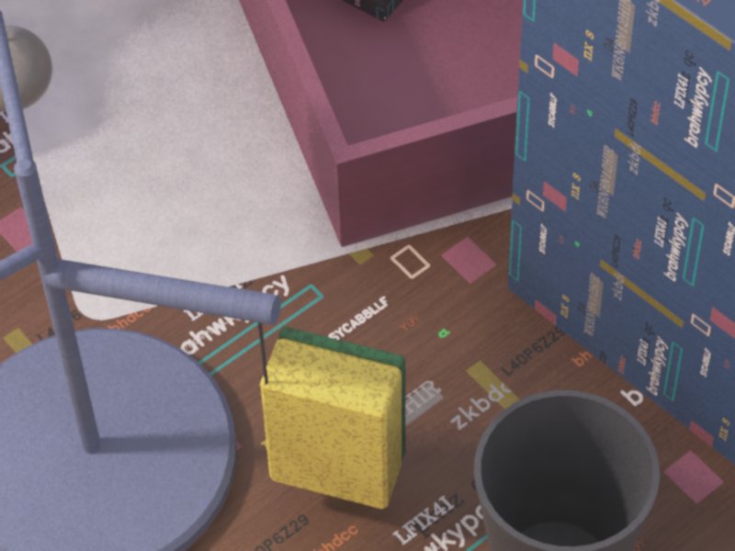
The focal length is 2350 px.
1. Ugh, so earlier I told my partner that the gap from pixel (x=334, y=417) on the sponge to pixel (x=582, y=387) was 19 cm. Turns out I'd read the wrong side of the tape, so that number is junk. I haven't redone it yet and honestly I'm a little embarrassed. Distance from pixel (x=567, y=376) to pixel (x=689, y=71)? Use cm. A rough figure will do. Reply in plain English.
The direct distance between pixel (x=689, y=71) and pixel (x=567, y=376) works out to 26 cm.
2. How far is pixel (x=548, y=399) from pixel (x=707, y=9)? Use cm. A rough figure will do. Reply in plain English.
From pixel (x=548, y=399) to pixel (x=707, y=9) it is 21 cm.
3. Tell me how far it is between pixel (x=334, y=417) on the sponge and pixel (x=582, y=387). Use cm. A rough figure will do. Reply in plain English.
In the real scene, pixel (x=334, y=417) on the sponge and pixel (x=582, y=387) are separated by 18 cm, point to point.
